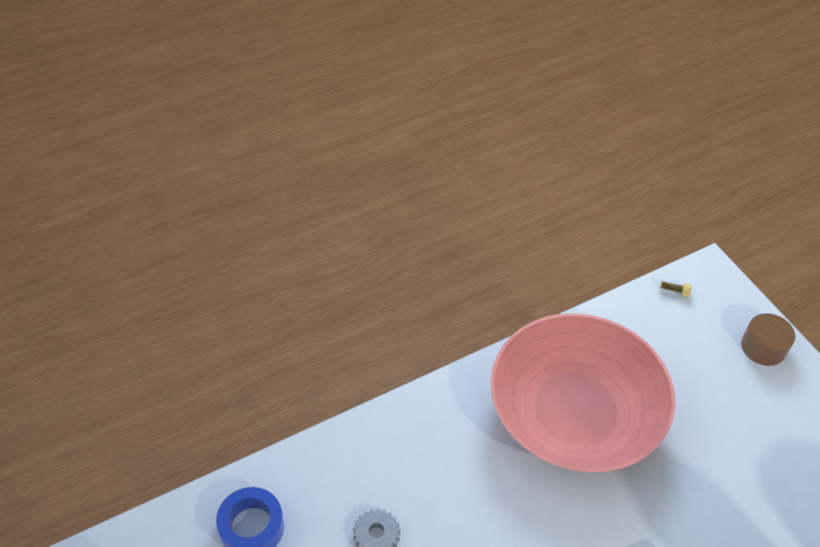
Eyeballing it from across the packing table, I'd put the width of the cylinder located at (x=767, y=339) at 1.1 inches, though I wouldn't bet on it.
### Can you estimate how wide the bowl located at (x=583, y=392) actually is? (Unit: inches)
Around 5.9 inches, I'd say.

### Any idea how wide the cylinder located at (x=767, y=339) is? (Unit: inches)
1.5 inches or so.

